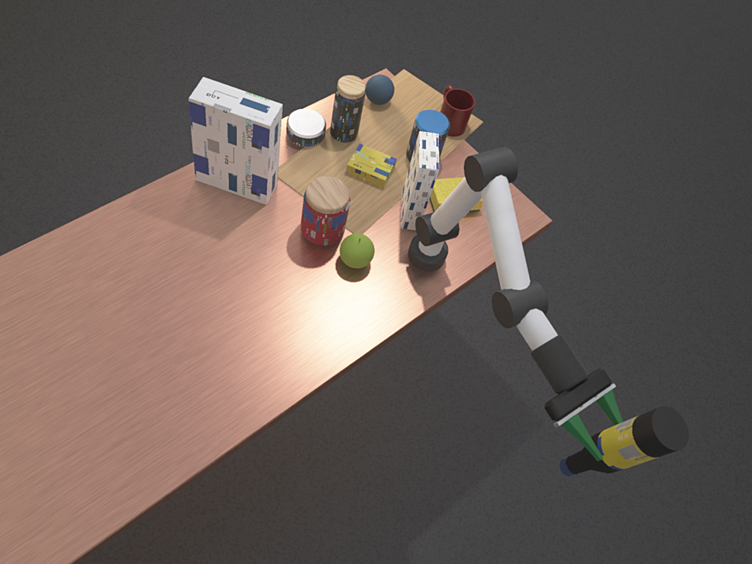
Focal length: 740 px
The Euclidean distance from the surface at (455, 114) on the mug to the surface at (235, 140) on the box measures 20.1 in.
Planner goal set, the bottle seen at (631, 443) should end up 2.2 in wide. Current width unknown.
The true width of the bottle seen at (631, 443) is 2.3 in.
